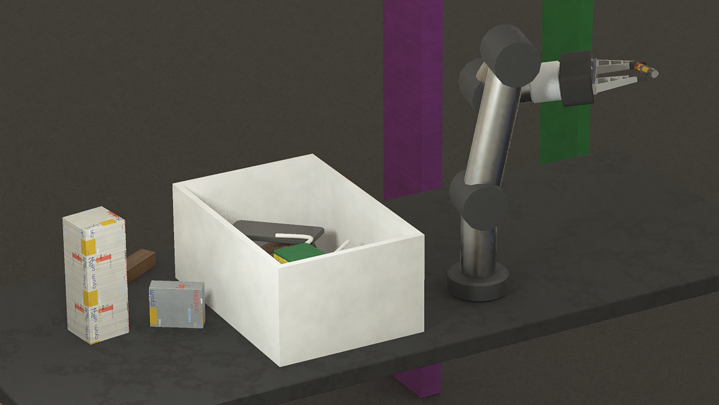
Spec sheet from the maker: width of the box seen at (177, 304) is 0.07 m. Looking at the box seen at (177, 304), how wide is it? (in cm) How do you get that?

Physical span: about 7.0 cm, as given
There's nothing to calculate: the width is 7.0 cm.
